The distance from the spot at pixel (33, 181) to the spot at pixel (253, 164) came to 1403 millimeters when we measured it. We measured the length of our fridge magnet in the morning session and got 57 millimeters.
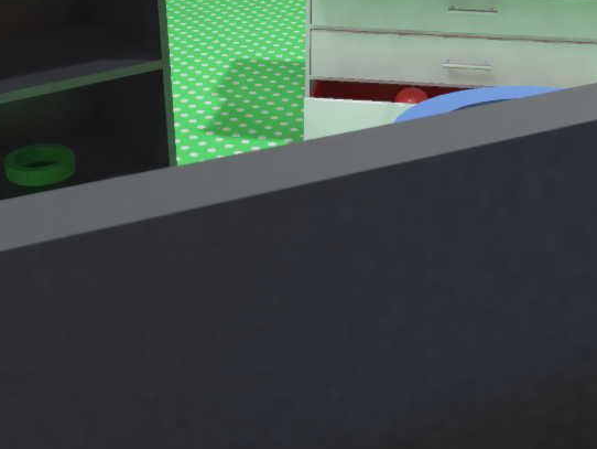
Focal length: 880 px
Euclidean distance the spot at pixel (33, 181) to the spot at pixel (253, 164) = 1403 millimeters
